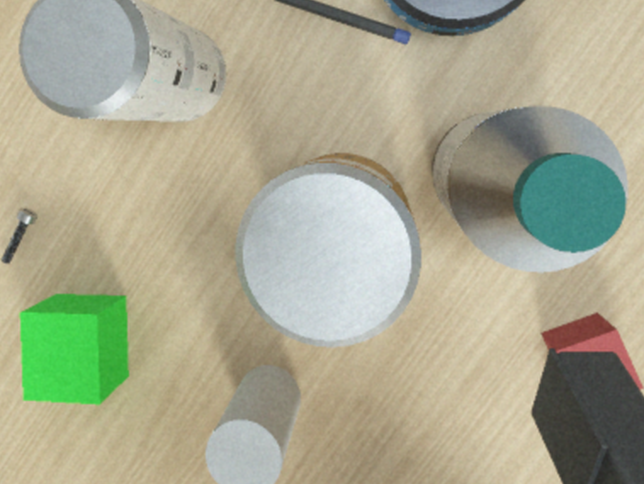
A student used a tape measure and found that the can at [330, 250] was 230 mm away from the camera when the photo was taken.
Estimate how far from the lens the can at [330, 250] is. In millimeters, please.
230 mm
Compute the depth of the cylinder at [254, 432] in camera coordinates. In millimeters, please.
about 277 mm
